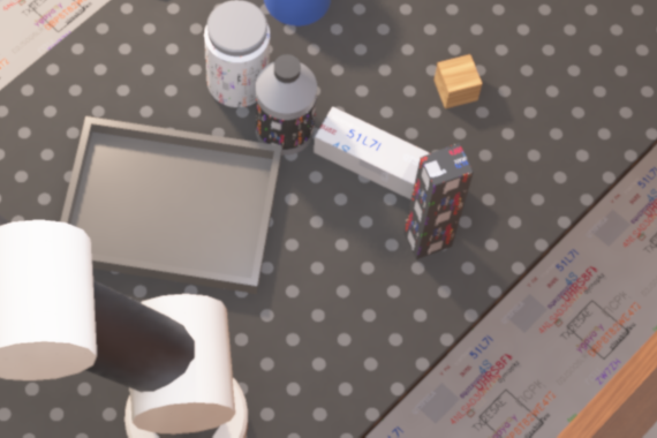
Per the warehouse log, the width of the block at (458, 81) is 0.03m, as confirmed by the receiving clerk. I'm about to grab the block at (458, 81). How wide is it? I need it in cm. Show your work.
Actual span = 3.0 cm, as given
No estimate is needed, so the answer is 3.0 cm.
